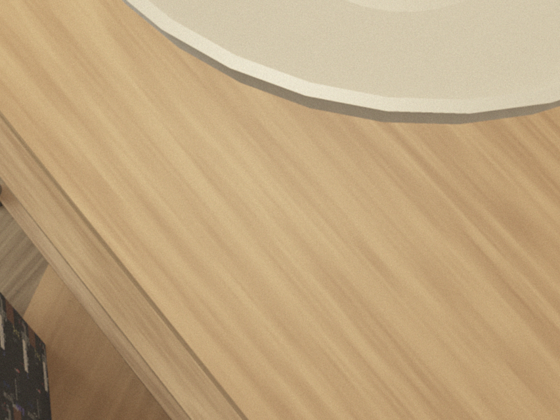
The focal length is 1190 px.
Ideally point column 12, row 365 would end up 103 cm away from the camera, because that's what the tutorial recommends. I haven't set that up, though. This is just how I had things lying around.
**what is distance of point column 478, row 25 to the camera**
about 30.9 cm

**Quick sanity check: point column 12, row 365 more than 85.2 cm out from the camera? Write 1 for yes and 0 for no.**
0

